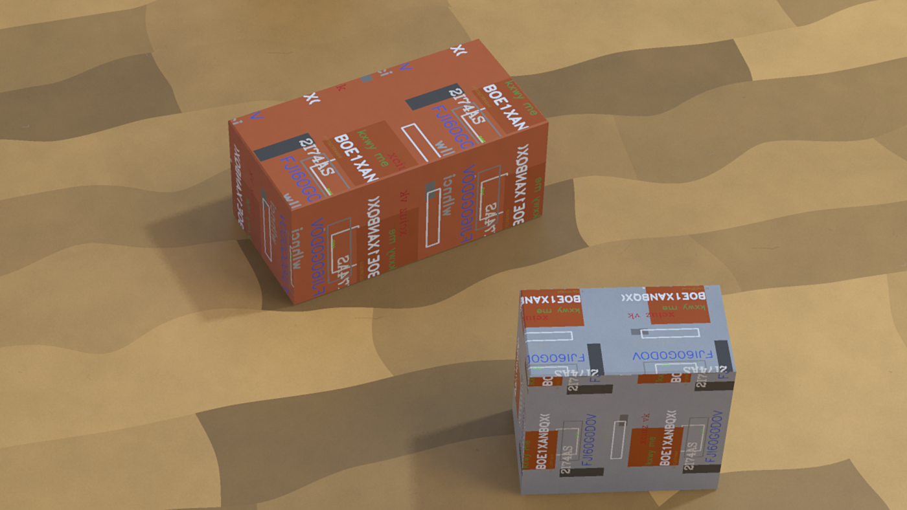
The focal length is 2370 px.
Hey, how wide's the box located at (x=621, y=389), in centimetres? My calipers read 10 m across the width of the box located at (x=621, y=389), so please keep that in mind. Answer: Roughly 10.2 centimeters. The 10 m figure must have the wrong number or unit.
